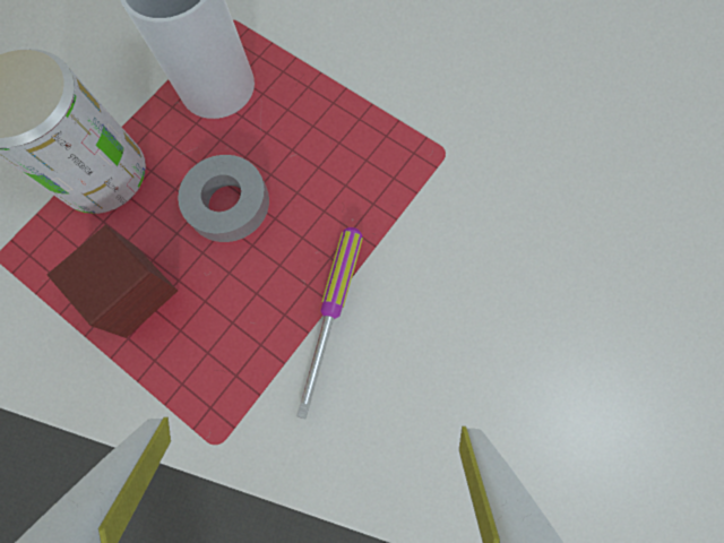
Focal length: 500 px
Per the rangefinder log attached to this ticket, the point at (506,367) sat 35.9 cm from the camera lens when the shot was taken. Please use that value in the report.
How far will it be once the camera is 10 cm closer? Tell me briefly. It works out to 25.9 cm.
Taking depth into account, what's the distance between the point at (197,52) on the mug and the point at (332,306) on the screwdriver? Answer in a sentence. The segment joining the point at (197,52) on the mug and the point at (332,306) on the screwdriver has a length of 20.4 cm.
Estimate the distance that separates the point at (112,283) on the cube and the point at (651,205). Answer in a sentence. A straight line from the point at (112,283) on the cube to the point at (651,205) would be 39.8 cm long.
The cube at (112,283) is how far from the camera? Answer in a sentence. The distance from the camera to the cube at (112,283) is 33.6 cm.
